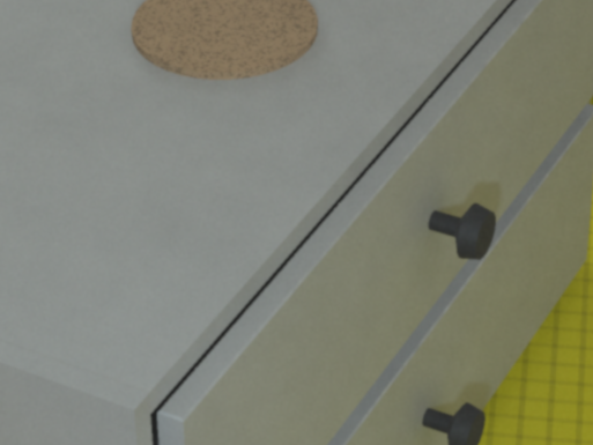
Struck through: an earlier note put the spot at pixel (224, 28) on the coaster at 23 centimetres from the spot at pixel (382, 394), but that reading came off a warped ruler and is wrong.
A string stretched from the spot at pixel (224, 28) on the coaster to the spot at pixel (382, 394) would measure 19 centimetres.
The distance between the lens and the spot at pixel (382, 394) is 103 centimetres.
